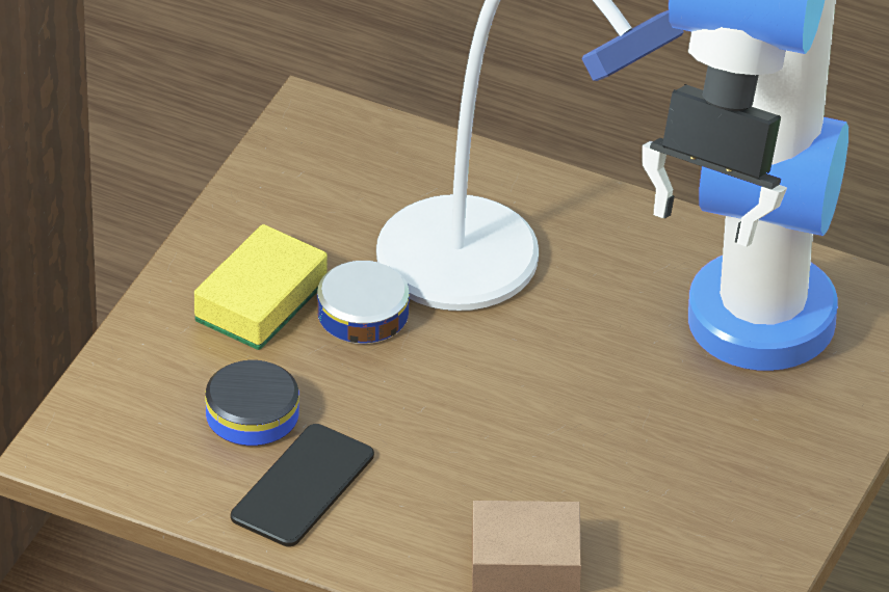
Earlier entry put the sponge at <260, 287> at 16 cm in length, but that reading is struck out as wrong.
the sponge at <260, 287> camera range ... 487 cm
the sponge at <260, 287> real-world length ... 12 cm
